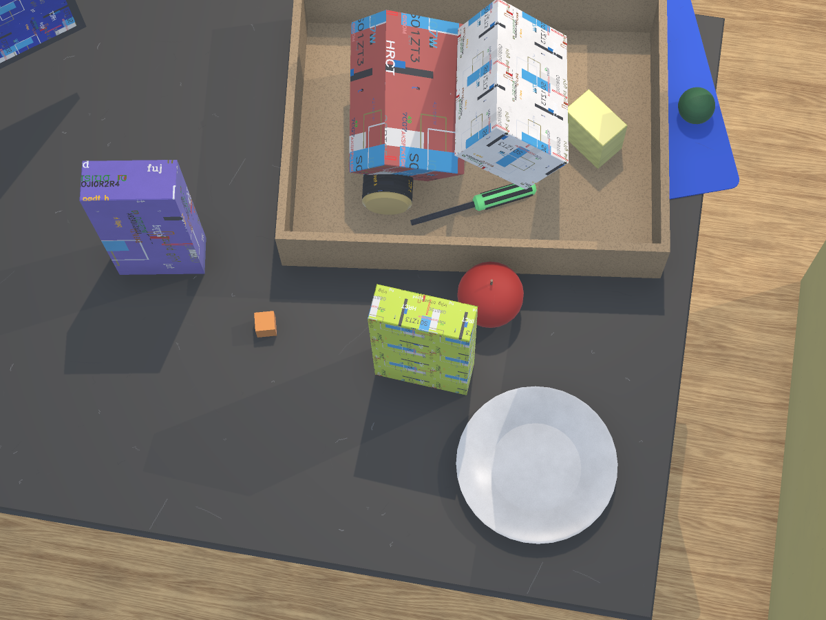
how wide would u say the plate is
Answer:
Approx. 16 centimeters
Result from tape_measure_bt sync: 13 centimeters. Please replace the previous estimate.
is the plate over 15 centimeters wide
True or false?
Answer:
False
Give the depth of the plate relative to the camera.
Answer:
Approx. 128 centimeters
